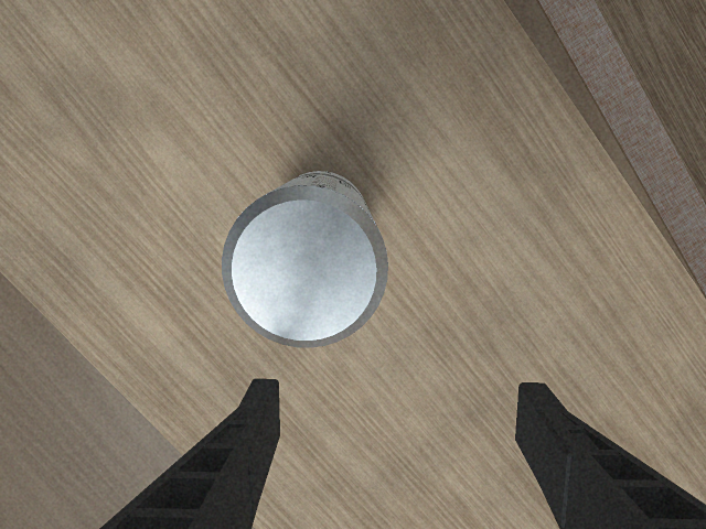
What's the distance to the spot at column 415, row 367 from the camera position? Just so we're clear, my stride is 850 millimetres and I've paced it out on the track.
311 millimetres
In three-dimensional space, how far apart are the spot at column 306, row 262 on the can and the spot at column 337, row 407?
180 millimetres
